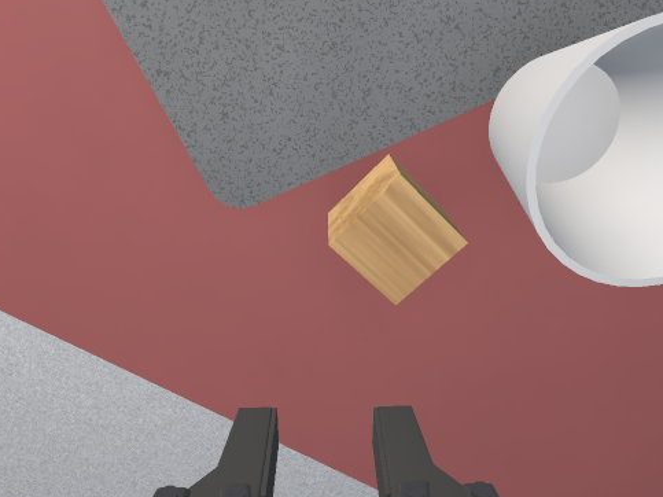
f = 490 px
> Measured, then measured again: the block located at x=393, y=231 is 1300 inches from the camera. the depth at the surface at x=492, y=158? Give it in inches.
9.4 inches.
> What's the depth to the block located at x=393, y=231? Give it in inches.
Roughly 8.2 inches. The 1300 inches figure must have the wrong number or unit.
